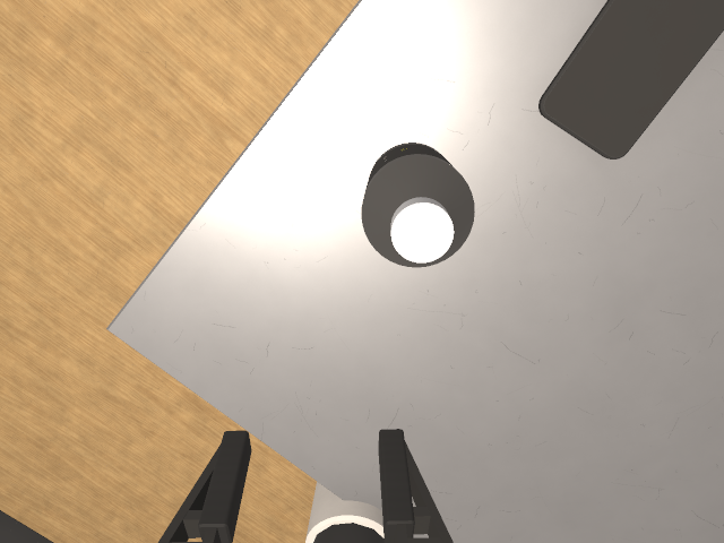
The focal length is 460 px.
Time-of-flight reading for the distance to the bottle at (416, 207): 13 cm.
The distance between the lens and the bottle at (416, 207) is 13 cm.
